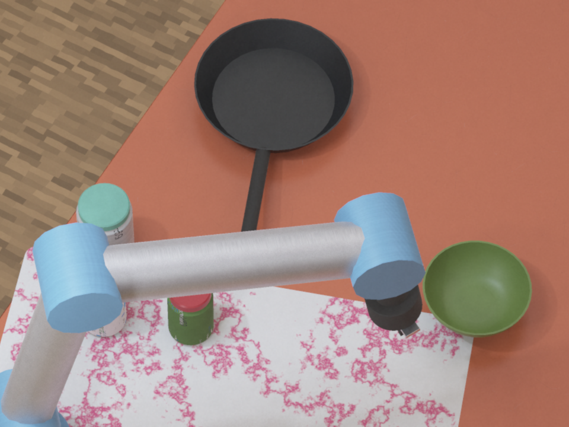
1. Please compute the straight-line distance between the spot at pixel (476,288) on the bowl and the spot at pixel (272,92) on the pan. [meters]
0.45
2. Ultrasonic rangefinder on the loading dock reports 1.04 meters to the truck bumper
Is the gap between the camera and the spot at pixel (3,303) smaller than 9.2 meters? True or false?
true
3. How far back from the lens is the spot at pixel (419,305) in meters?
3.7
